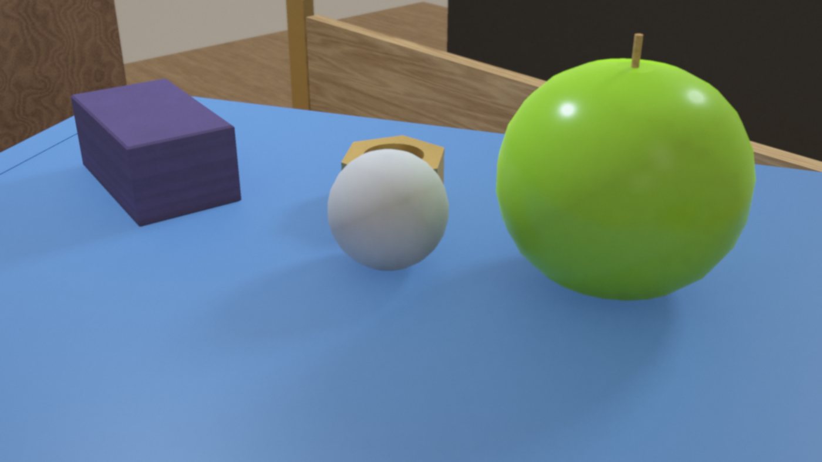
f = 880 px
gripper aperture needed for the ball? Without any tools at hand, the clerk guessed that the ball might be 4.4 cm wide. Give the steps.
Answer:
Distance from the camera ≈ 30.0 cm
Opposite edges: (345, 167), (430, 252)
Apparent span = √((430 - 345)² + (252 - 167)²) = 120 px
Actual span = distance from the camera × apparent span / focal length = 30.0 × 120 / 880 = 4.1 cm
